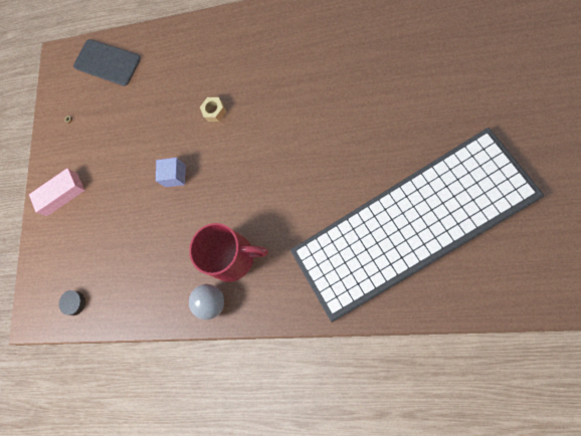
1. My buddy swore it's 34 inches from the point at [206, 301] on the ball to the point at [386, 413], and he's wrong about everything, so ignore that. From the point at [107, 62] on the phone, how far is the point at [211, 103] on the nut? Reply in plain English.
About 10.3 inches, straight-line.
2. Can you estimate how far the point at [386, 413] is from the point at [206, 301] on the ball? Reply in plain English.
That's roughly 40.2 inches.
